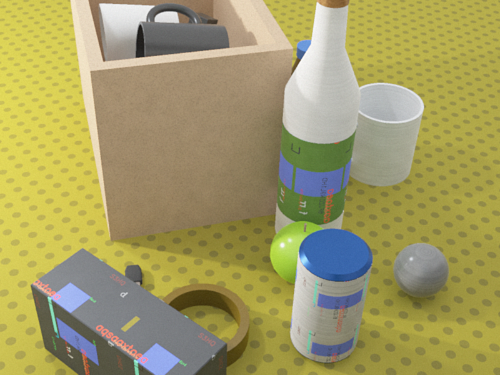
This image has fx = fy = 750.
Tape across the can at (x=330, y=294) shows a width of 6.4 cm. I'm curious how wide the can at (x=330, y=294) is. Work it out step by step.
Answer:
True size: about 6.4 cm (given)
Answer: 6.4 cm
